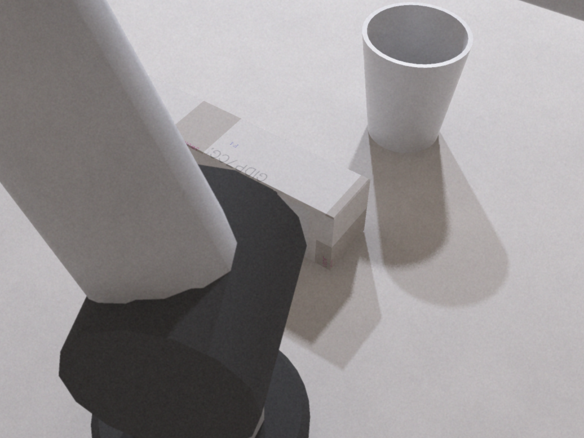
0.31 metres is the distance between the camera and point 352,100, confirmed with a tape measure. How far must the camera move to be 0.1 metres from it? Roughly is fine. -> 0.21 metres
